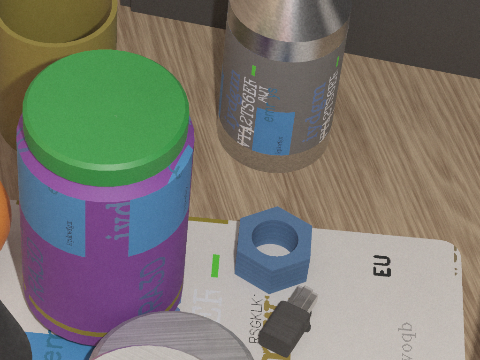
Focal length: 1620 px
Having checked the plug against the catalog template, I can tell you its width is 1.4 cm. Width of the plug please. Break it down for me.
Physical size: about 1.4 cm (your figure)
So the width is 1.4 cm.
